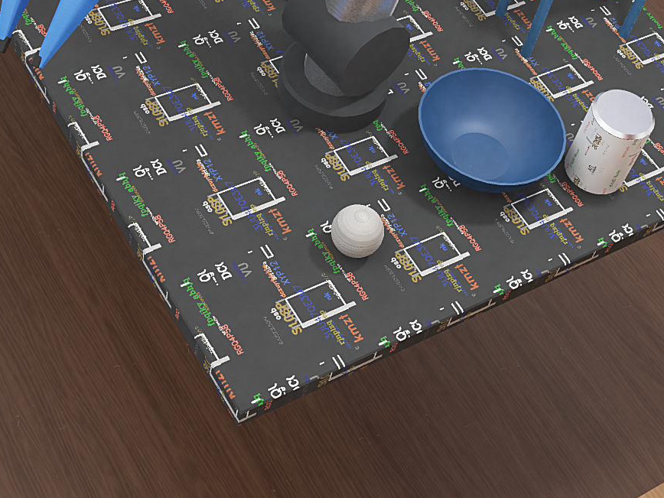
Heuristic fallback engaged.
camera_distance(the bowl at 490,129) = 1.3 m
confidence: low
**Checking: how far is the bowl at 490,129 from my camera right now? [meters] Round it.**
Approx. 1.5 m

